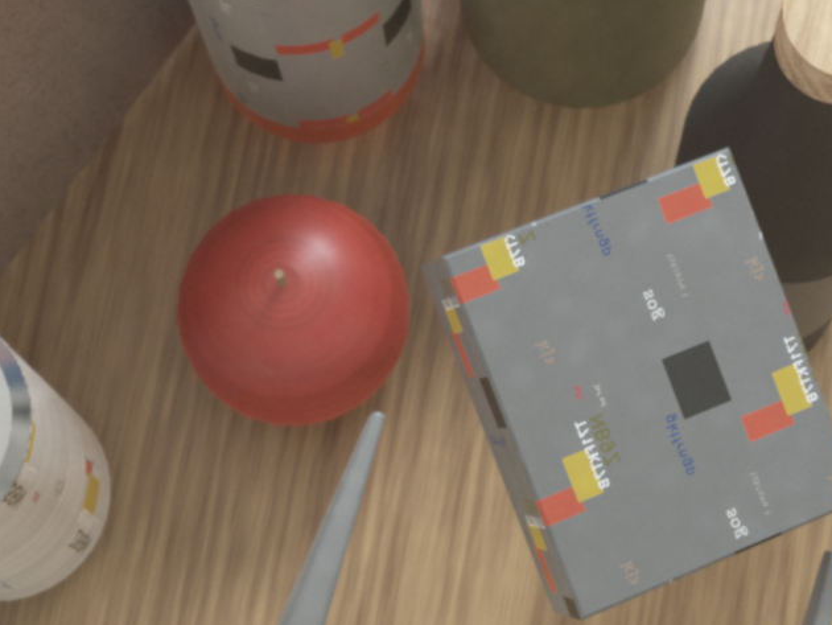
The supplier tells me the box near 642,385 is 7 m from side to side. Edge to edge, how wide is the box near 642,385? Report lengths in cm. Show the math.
7 m can't be right, so I'll go by the picture.
Distance ≈ 47.1 cm
Edge pixels: (489, 446), (796, 328)
Size in pixels = √((796 - 489)² + (446 - 328)²) = 329 px
Focal length ≈ 2180 px
True size = distance · size in pixels / focal length = 47.1 · 329 / 2180 = 7.1 cm
